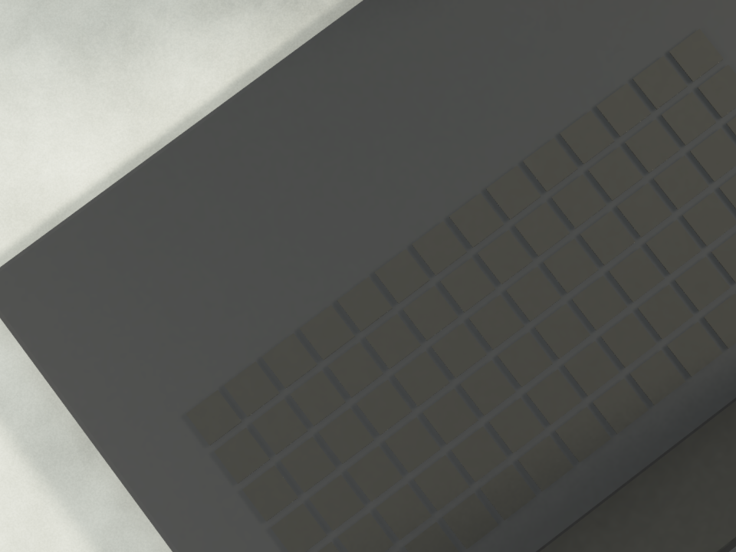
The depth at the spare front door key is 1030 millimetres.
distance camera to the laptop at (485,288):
859 millimetres.
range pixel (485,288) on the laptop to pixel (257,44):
141 millimetres.
